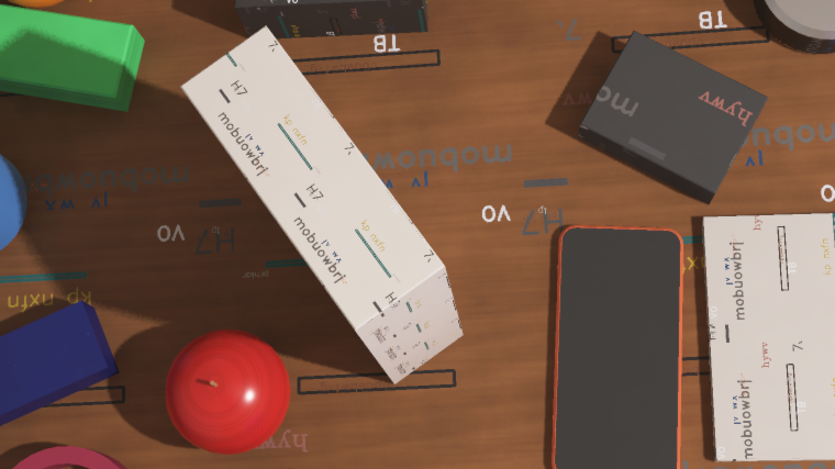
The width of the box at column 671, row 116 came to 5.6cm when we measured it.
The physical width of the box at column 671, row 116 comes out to 5.6cm.
